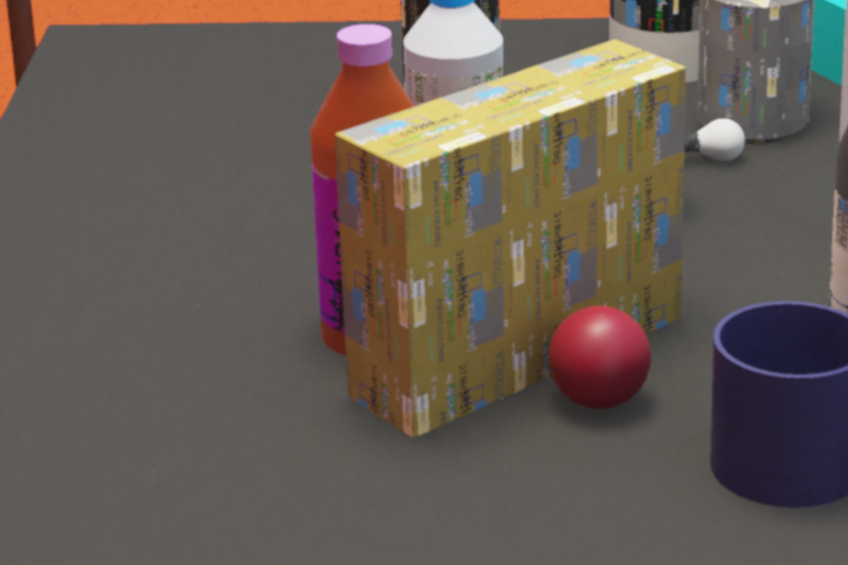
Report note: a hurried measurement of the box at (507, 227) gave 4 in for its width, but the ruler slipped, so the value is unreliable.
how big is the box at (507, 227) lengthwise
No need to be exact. 8 in
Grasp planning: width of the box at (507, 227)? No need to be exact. 6 in
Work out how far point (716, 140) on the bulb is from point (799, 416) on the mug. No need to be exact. 17 in
